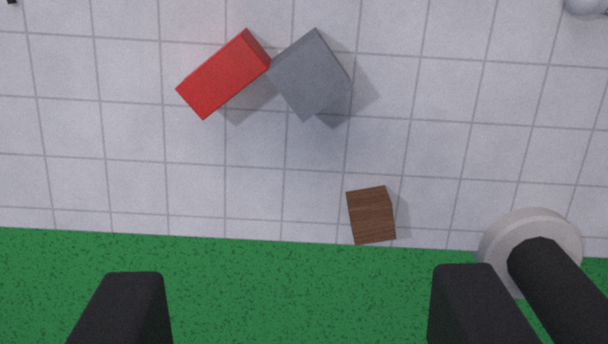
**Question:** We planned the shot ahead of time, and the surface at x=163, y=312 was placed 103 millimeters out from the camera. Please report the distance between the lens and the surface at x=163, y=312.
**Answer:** 103 millimeters

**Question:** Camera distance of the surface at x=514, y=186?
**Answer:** 413 millimeters

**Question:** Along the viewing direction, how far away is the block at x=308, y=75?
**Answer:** 329 millimeters

